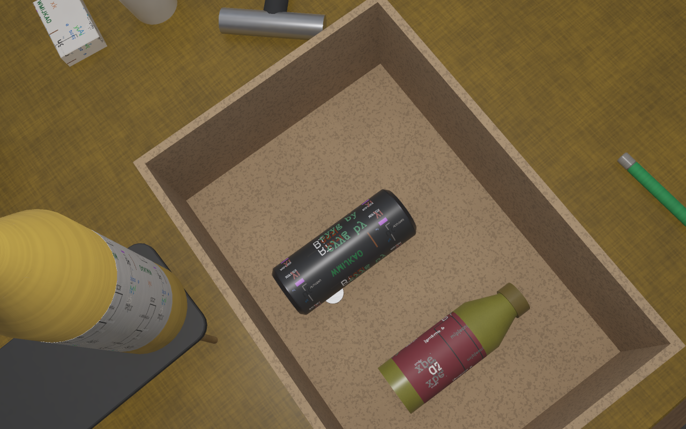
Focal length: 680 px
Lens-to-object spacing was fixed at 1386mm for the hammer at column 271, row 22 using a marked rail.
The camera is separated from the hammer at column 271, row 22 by 1386mm.
